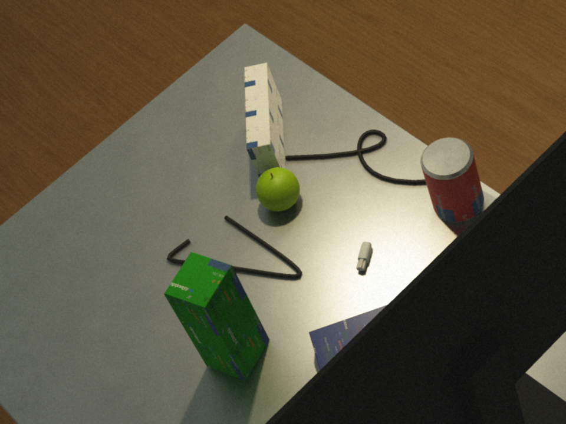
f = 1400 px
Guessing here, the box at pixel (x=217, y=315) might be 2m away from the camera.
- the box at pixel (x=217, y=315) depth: 1.83m
